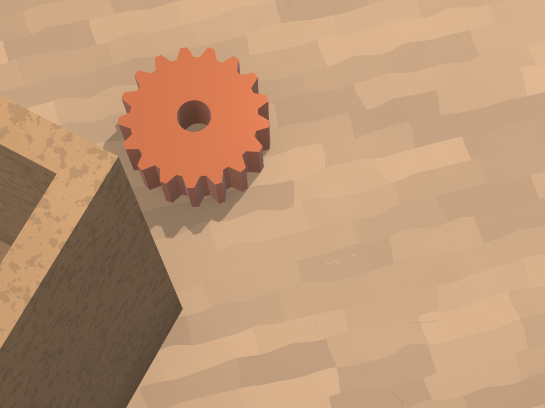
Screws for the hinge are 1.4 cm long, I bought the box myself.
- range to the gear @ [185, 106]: 42.2 cm
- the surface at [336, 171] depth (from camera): 43.5 cm
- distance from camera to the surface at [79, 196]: 25.4 cm
